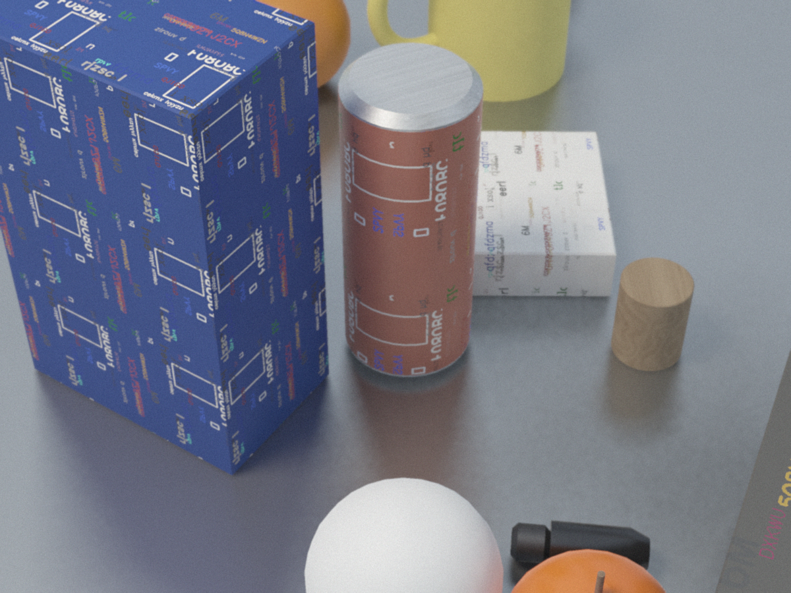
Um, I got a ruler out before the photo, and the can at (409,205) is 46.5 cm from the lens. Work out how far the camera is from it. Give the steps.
Distance from the camera = 46.5 cm (as stated)
So the depth is 46.5 cm.
